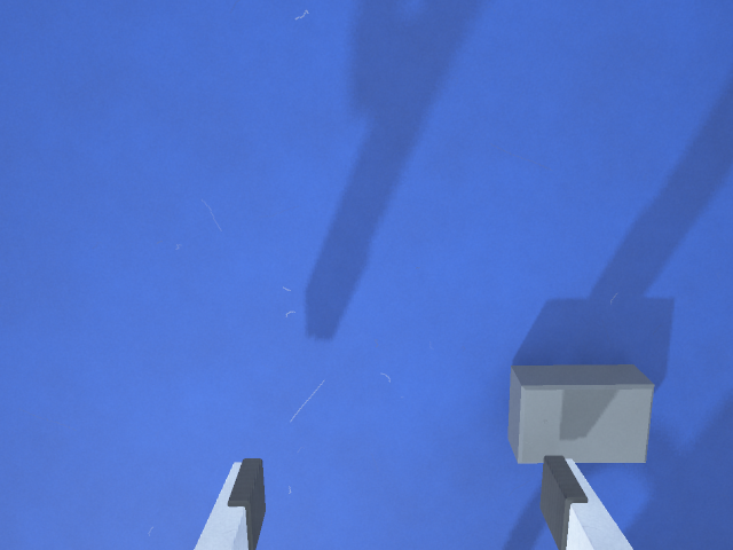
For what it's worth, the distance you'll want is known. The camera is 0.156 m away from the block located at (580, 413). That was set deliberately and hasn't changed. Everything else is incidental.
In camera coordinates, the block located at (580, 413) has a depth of 0.156 m.
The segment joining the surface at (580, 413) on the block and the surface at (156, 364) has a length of 0.119 m.
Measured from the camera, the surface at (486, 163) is 0.155 m away.
